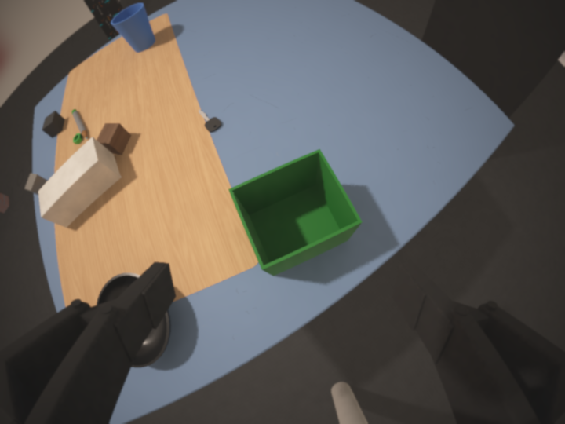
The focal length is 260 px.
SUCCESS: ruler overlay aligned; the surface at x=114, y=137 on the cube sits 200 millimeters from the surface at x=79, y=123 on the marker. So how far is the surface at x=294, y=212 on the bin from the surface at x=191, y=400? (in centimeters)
160 centimetres.
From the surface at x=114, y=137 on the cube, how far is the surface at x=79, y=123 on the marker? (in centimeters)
20 centimetres.
